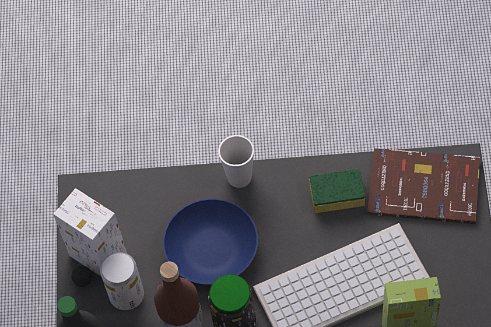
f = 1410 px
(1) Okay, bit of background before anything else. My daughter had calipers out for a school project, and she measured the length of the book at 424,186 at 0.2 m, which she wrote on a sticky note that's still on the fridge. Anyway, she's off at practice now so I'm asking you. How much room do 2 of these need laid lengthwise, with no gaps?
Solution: 0.4 m
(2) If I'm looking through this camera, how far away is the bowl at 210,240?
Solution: Approx. 2.69 m
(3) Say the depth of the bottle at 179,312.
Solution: Approx. 2.42 m
